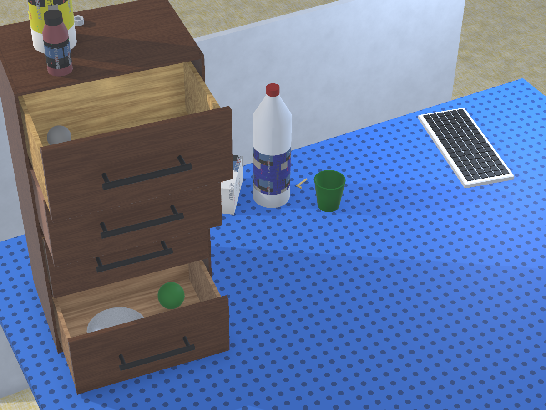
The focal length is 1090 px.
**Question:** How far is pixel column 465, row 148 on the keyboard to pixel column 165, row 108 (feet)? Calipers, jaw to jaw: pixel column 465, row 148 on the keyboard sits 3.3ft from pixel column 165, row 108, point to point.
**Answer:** 3.3ft.

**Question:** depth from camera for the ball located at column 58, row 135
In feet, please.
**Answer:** 6.4ft.

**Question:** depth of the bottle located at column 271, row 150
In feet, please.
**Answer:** 8.2ft.

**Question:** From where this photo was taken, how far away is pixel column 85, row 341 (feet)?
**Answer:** 6.8ft.

